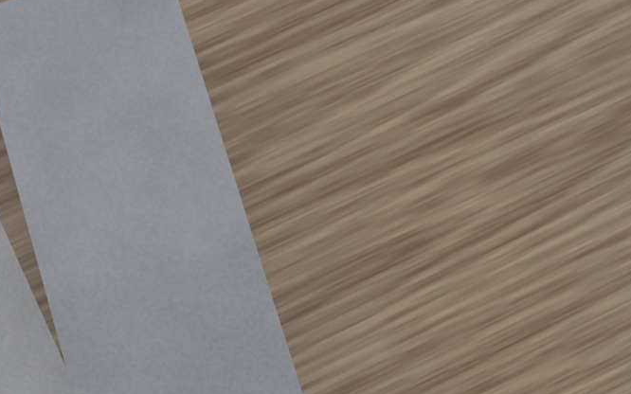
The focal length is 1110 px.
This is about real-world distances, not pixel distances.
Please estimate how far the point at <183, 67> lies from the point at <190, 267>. Roughly 3.8 centimetres.
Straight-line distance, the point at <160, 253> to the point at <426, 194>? Roughly 7 centimetres.
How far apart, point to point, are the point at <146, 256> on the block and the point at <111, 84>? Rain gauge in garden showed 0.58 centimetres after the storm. Roughly 3.3 centimetres.
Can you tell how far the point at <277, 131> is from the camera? Roughly 24.5 centimetres.
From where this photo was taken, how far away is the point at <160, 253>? Roughly 19.8 centimetres.
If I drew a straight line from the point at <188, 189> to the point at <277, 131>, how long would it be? Roughly 4.7 centimetres.
